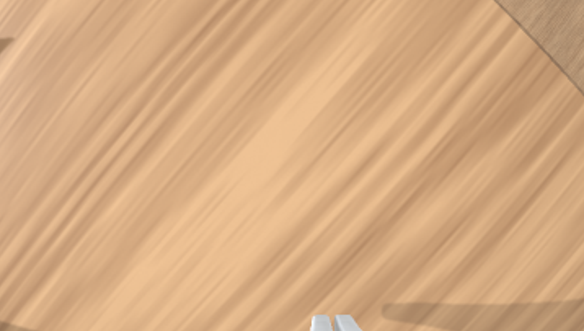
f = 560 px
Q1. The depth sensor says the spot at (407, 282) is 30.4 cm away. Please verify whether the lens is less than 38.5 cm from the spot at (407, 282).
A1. Yep

